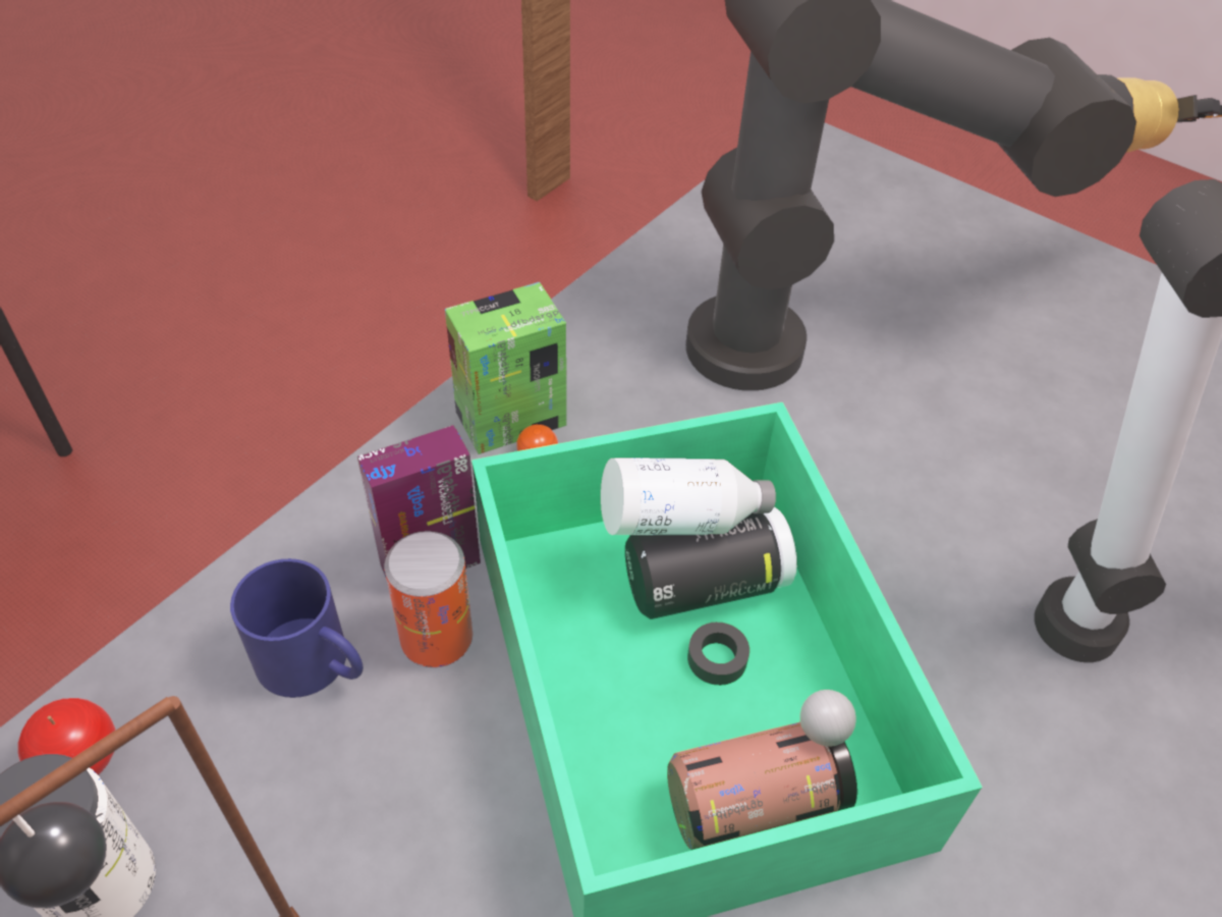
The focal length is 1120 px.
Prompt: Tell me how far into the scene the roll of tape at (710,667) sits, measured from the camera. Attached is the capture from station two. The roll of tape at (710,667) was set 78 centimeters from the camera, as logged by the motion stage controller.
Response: 78 centimeters.

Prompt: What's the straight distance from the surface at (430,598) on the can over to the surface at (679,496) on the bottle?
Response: 17.8 centimeters.

